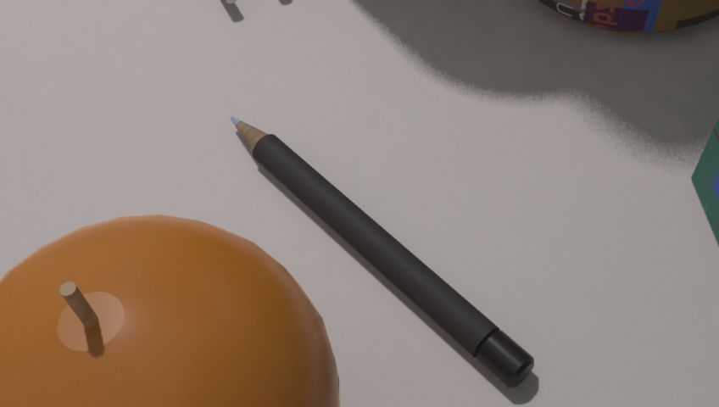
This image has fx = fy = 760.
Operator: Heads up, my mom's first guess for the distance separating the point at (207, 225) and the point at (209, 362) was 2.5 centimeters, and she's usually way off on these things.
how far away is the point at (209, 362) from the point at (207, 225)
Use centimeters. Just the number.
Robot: 3.5
